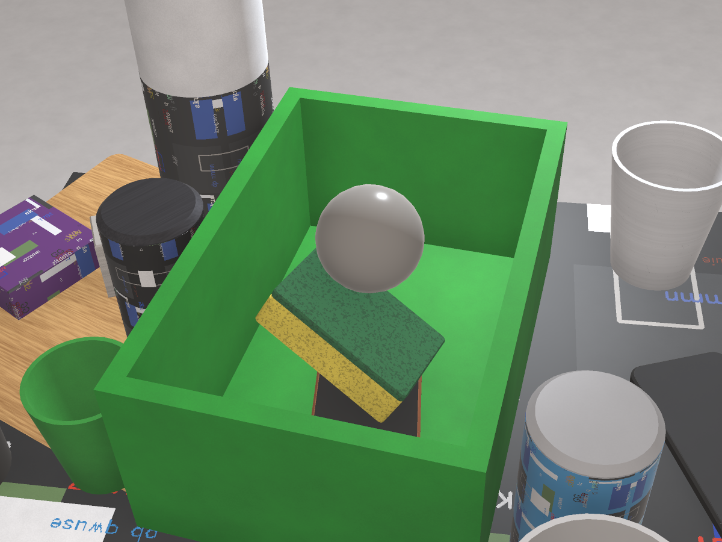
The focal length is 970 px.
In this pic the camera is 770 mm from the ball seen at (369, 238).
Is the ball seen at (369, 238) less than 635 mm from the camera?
no
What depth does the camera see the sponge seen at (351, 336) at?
about 801 mm
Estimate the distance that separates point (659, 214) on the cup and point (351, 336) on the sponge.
about 315 mm
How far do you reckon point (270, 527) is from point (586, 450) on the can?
about 249 mm
